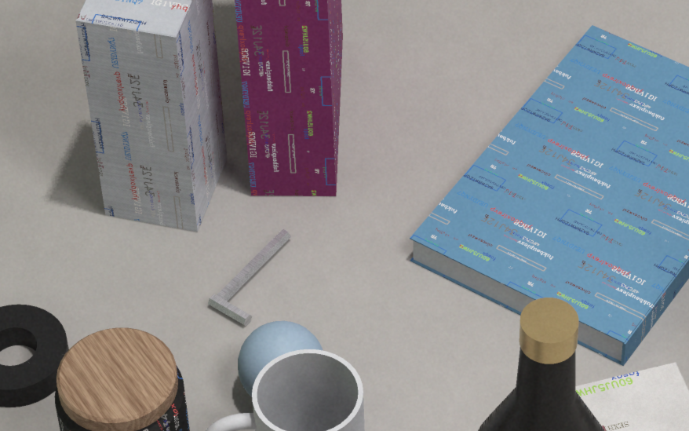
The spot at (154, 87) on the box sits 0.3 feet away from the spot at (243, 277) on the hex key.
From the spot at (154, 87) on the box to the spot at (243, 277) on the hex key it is 0.3 feet.
